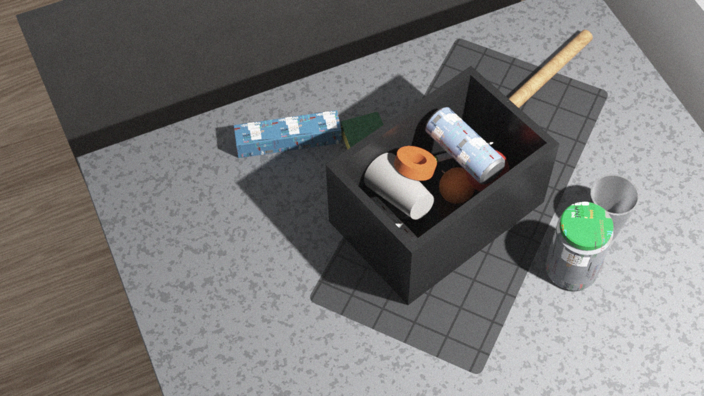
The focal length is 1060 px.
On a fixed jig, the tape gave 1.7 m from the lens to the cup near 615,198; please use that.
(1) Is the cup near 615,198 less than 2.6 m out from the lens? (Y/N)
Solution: Y
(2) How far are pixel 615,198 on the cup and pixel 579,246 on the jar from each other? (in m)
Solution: ~0.2 m
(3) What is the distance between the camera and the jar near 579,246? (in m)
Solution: ~1.6 m
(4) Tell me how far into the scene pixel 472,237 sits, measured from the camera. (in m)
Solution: ~1.6 m
